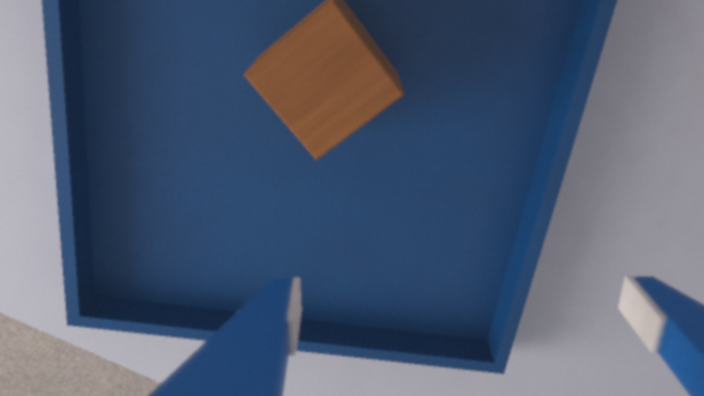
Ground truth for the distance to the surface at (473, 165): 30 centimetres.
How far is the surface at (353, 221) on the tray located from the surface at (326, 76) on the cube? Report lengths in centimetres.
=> 9.8 centimetres
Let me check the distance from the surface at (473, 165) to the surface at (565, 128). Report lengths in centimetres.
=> 4.9 centimetres
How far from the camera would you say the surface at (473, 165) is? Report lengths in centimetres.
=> 30 centimetres
